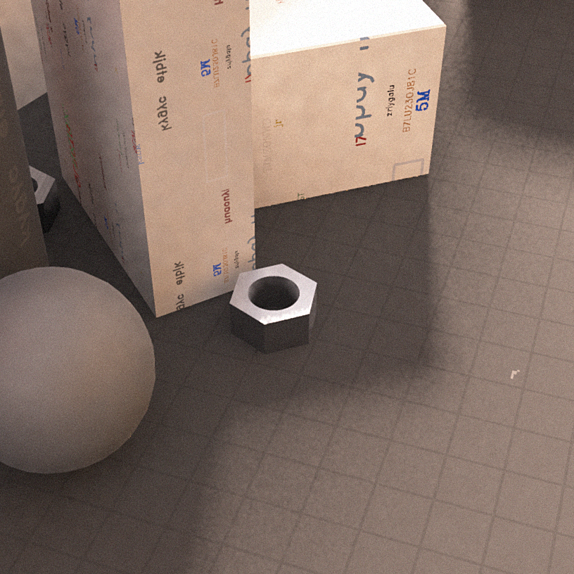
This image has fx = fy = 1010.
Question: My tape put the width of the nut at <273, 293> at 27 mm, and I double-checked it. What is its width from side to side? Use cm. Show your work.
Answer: Physical size = 2.7 cm, as given
No estimate is needed, so the answer is 2.7 cm.
